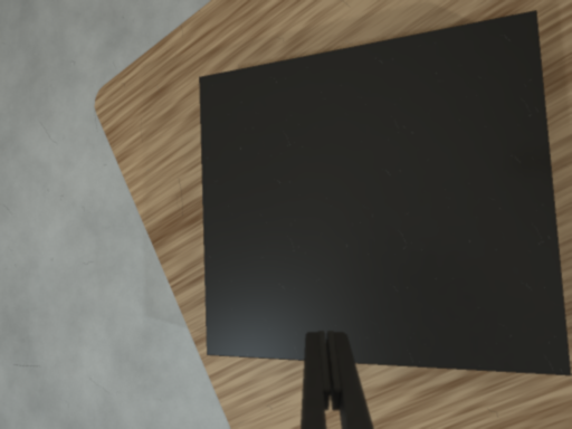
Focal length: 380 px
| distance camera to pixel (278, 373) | 26.7 centimeters |
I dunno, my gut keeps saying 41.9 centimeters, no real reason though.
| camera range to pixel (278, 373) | 26.7 centimeters |
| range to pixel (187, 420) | 28.8 centimeters |
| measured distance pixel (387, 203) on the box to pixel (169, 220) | 17.2 centimeters |
